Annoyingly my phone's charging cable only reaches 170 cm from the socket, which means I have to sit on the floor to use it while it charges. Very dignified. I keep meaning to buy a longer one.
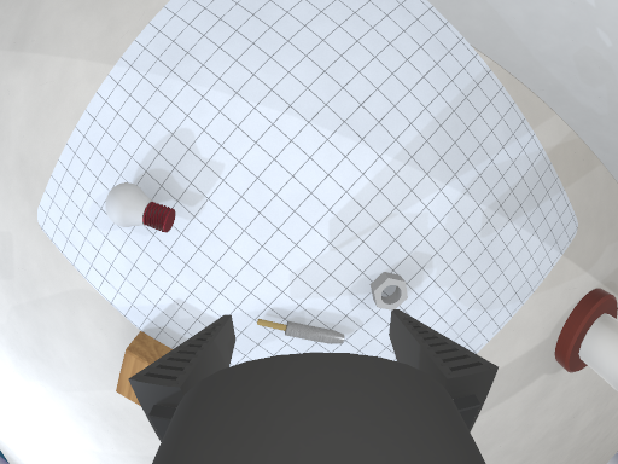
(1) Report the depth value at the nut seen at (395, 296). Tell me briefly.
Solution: It's roughly 16.8 cm from the lens.
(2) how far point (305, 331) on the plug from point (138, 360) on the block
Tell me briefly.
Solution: It's about 11 cm.
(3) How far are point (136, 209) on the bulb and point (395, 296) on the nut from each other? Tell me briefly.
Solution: 15.4 cm or so.
